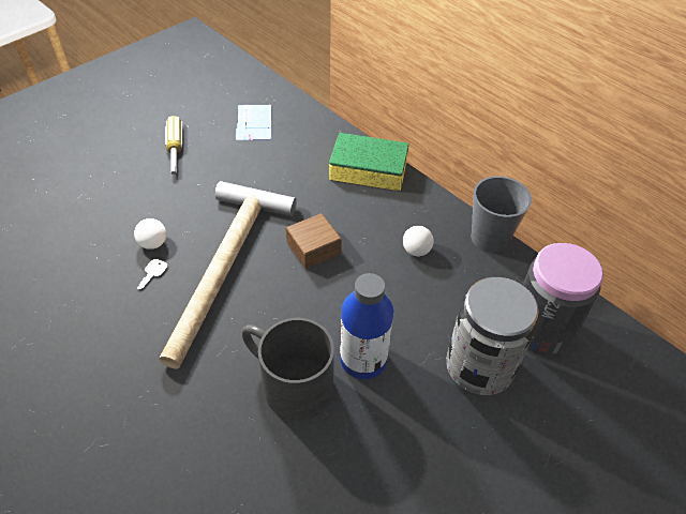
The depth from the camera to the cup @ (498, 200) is 85.9 cm.
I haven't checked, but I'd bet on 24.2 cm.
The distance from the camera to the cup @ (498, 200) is 85.9 cm.
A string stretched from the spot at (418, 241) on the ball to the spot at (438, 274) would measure 5.2 cm.
